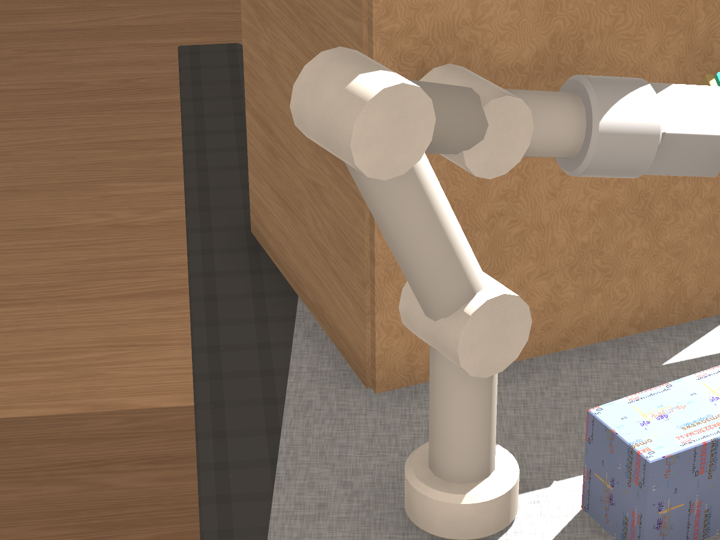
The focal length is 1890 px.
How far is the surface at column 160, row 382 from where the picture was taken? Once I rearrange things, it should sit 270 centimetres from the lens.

That's 268.5 centimetres.

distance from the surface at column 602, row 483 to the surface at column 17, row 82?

About 261.3 centimetres apart.

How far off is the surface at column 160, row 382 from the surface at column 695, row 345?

I'd say 143.3 centimetres.

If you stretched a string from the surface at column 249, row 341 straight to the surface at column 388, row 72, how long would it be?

Close to 41.6 centimetres.

